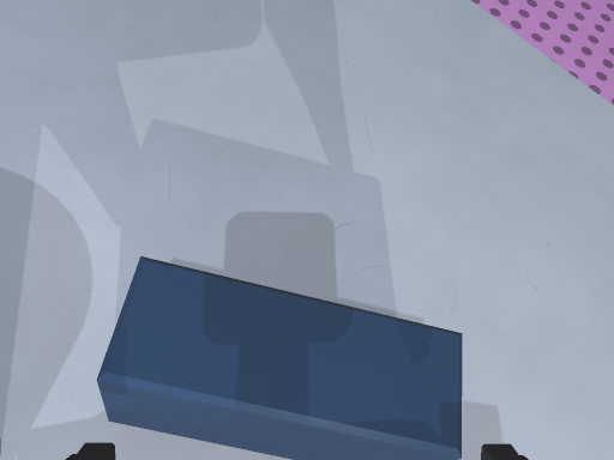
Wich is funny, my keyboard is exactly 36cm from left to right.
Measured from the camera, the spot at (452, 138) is 23.1cm away.
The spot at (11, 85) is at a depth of 19.7cm.
